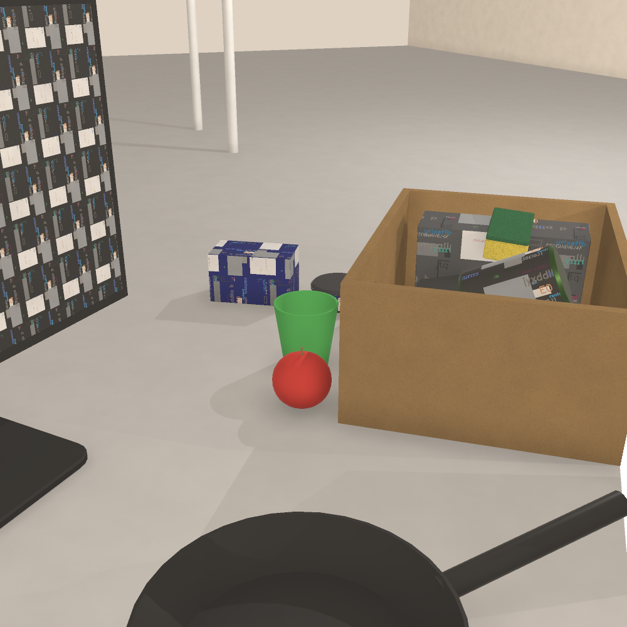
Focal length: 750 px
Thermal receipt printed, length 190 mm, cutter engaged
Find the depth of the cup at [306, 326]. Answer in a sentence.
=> The cup at [306, 326] has a depth from the camera of 910 mm.
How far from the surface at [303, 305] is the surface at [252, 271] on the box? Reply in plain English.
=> Straight-line distance, the surface at [252, 271] on the box to the surface at [303, 305]: 175 mm.
